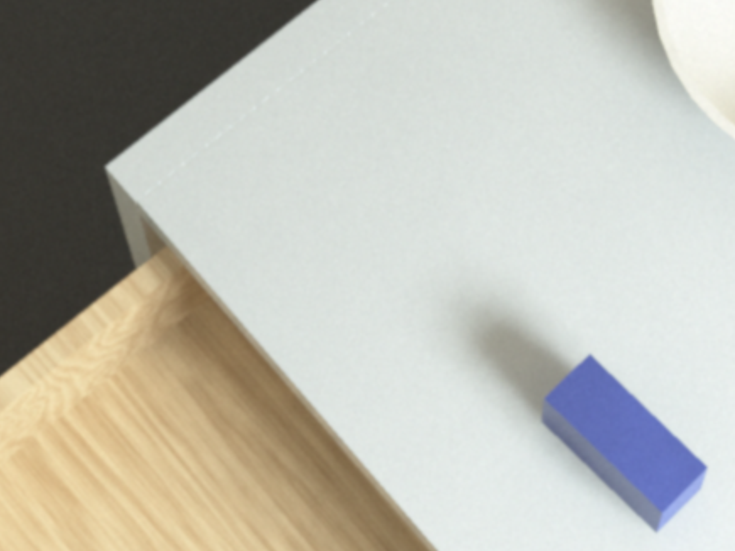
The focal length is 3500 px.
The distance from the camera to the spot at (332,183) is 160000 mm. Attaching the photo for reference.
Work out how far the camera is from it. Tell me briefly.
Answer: 160000 mm can't be right. It looks like about 1035 mm.
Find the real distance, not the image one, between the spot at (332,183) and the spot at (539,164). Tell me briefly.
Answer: roughly 62 mm
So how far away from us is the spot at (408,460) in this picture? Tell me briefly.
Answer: 1012 mm or so.
